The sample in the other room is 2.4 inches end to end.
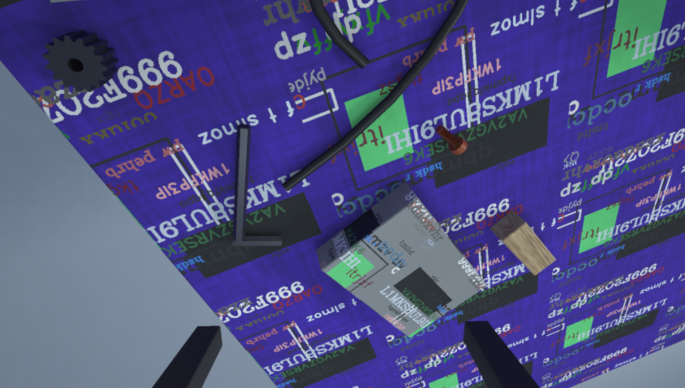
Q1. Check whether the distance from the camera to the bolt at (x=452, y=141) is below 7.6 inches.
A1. No.

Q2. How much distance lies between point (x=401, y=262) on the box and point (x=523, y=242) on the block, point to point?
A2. About 4.4 inches.

